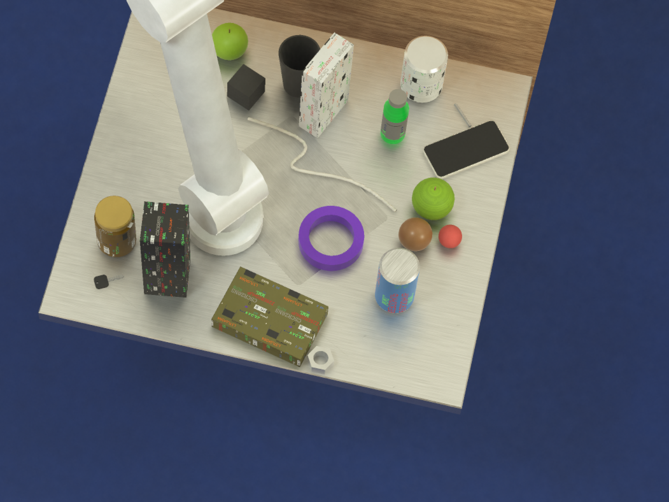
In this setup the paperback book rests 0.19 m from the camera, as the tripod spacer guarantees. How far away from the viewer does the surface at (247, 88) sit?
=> Maybe 3.77 m.
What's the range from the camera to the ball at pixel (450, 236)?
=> I'd say 3.68 m.
